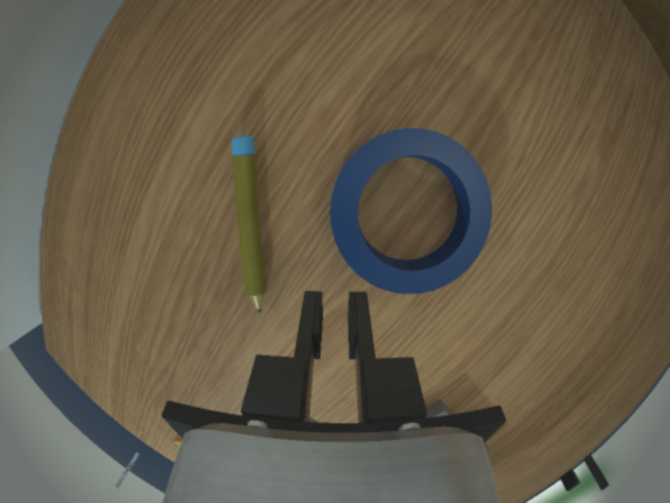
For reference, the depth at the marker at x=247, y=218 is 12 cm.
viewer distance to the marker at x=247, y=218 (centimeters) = 12
